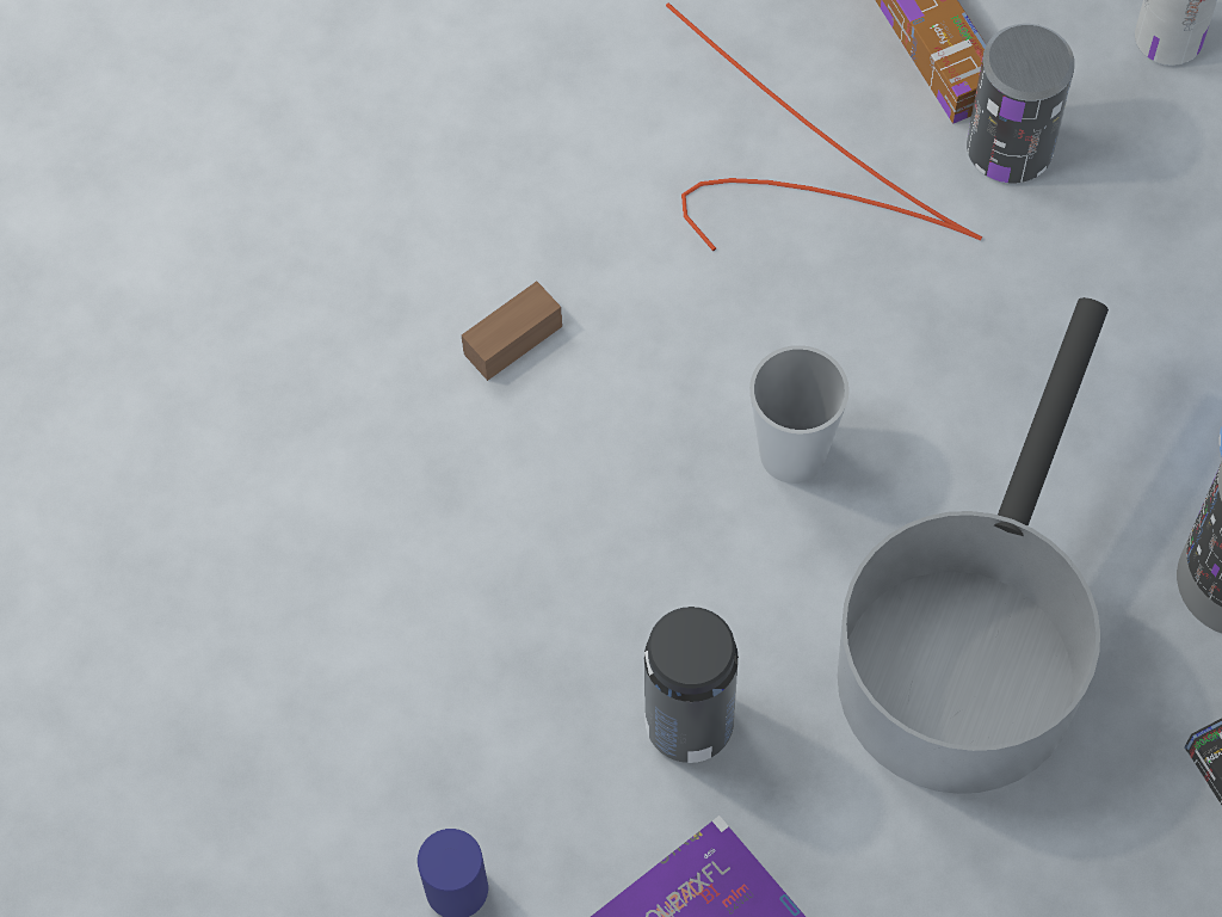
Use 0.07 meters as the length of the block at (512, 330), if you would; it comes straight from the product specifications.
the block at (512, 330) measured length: 0.07 meters
